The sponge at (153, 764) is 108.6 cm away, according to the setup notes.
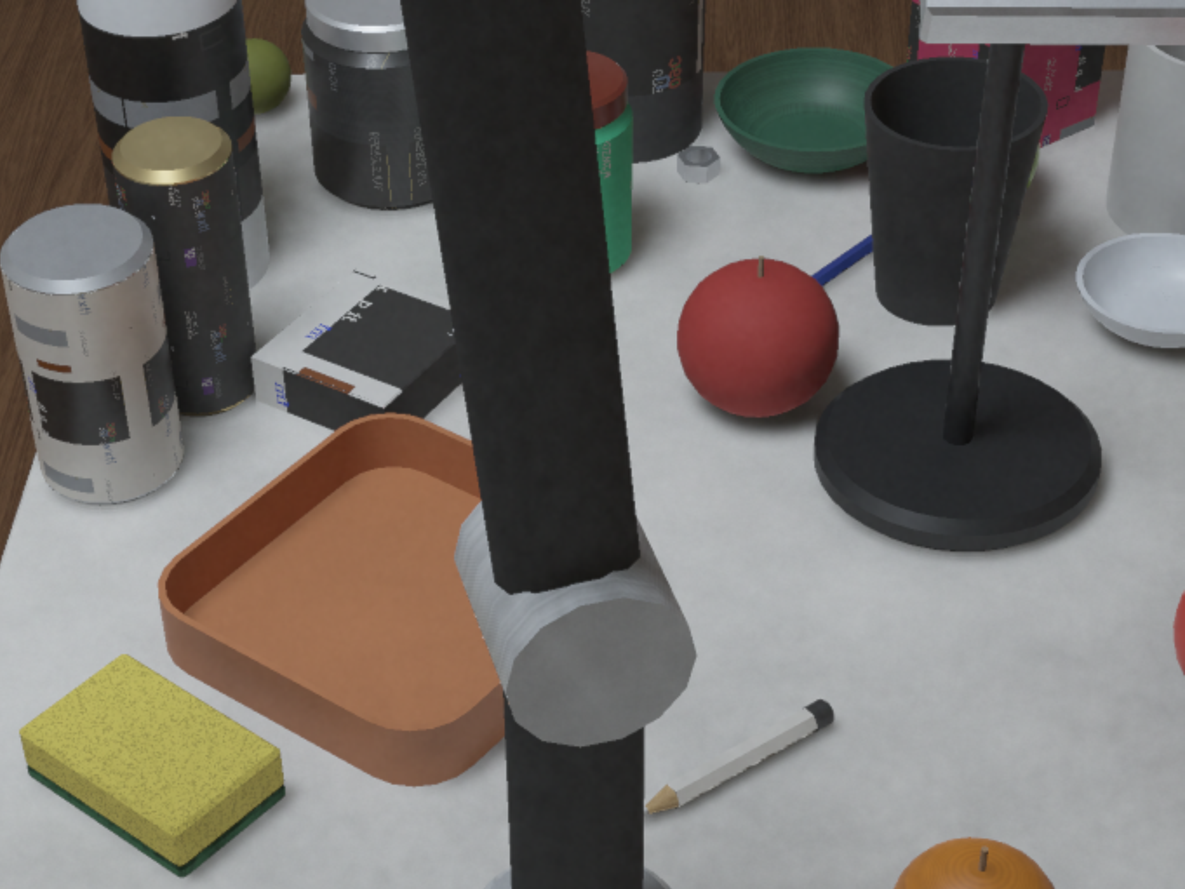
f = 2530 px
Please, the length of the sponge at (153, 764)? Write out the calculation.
Distance = 108.6 cm (your figure)
Endpoints: (61, 699), (247, 825)
Size in the image = sqrt((247 - 61)^2 + (825 - 699)^2) = 225 px
Actual size = distance * size in the image / focal length = 108.6 * 225 / 2530 = 9.7 cm
